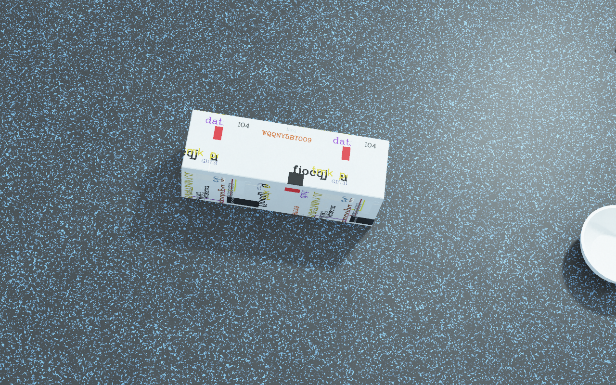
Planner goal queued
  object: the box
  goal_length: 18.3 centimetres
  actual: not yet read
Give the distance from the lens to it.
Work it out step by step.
True size ≈ 20.0 cm
Edge pixels: (184, 152), (385, 184)
Size in pixels = √((385 - 184)² + (184 - 152)²) = 204 px
Focal length ≈ 990 px
Distance = focal length × true size / size in pixels = 990 × 20.0 / 204 = 97.1 cm
